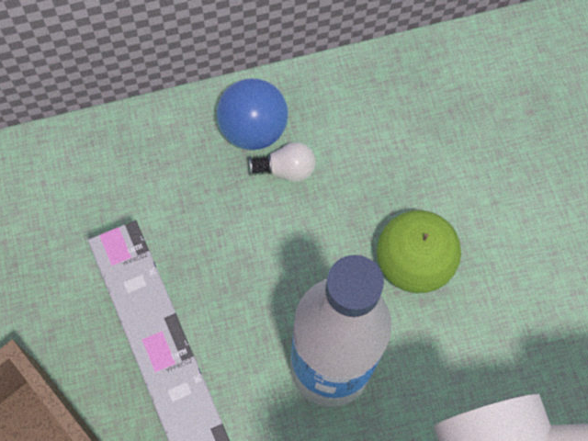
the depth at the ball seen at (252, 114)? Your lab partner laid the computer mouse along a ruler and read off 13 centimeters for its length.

74.1 centimeters

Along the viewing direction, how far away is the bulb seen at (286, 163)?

75.6 centimeters

